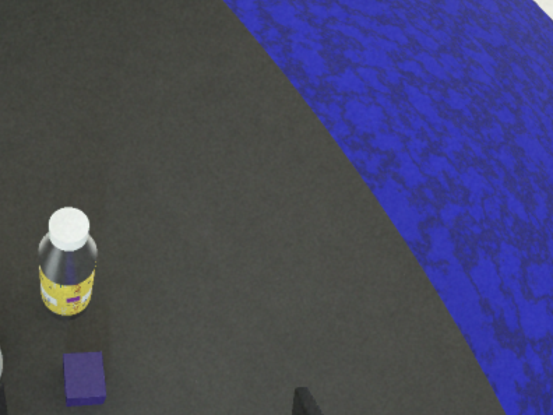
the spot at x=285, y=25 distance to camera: 203.9 centimeters.
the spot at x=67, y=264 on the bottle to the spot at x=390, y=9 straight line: 253.5 centimeters.
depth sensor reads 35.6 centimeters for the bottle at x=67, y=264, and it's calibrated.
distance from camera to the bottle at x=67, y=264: 35.6 centimeters.
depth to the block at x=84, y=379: 38.1 centimeters.
